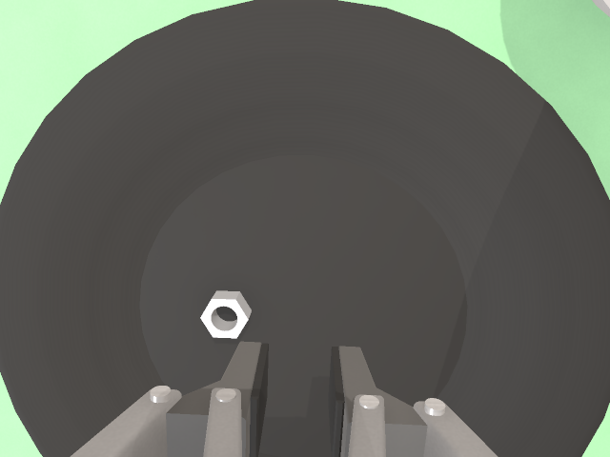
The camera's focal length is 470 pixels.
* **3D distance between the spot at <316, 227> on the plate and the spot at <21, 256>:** 4.2 inches
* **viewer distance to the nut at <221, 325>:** 7.2 inches
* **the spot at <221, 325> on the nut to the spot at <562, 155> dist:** 5.3 inches
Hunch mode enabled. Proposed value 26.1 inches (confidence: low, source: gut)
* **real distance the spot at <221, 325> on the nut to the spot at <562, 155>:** 5.3 inches
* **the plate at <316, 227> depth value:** 6.9 inches
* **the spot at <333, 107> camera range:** 6.3 inches
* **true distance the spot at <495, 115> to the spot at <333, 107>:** 2.1 inches
